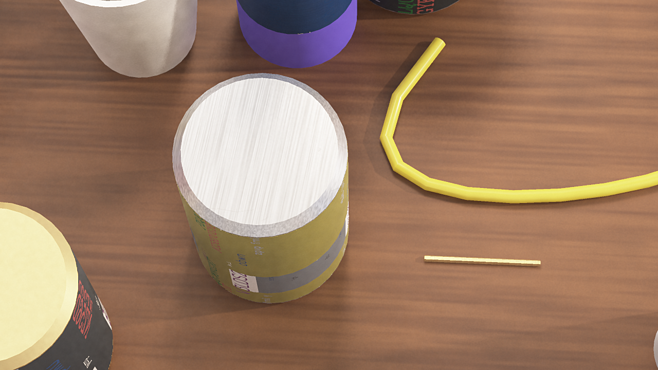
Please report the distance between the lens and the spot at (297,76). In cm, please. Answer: 80.2
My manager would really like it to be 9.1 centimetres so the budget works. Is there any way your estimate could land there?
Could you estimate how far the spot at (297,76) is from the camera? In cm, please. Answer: 80.2
